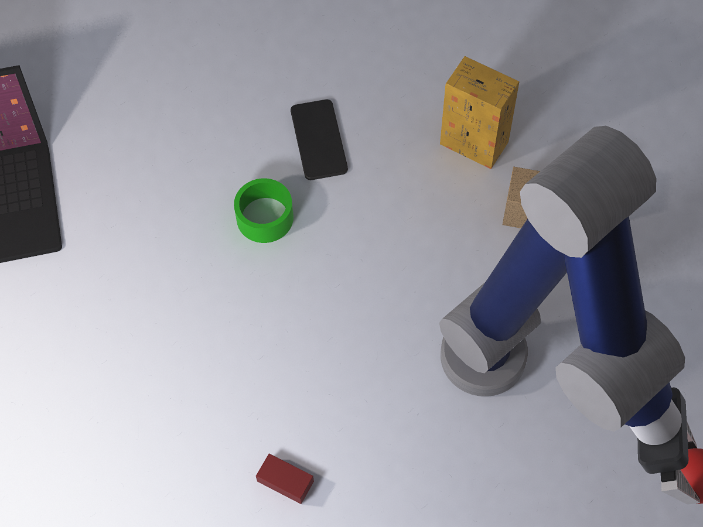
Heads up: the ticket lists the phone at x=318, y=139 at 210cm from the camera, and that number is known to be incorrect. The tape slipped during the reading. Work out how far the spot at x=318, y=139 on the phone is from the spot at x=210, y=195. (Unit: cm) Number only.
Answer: 21
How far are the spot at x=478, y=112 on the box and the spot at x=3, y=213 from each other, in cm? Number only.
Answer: 78
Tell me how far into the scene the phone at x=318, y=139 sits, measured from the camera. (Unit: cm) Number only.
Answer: 213
